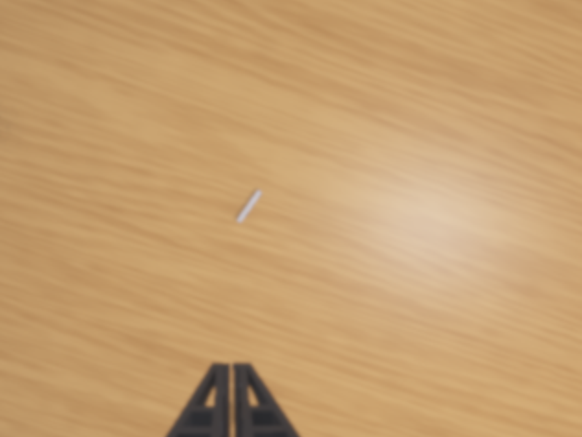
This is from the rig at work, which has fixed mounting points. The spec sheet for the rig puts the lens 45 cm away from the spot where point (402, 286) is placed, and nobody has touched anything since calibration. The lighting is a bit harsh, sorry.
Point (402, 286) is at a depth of 45 cm.
